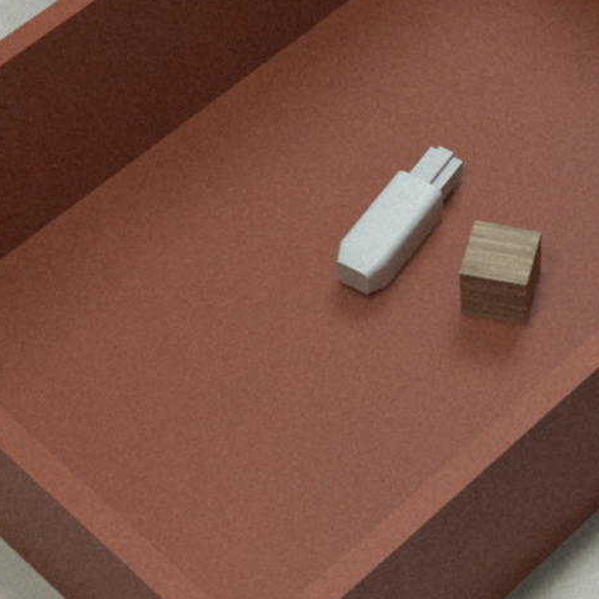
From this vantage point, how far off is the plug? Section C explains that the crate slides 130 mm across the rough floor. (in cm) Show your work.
True span: about 1.8 cm
Opposite edges: (376, 199), (423, 237)
Span in the image = sqrt((423 - 376)^2 + (237 - 199)^2) = 60 px
Focal length: about 2090 px
Distance from the camera = focal length * true span / span in the image = 2090 * 1.8 / 60 = 62.7 cm
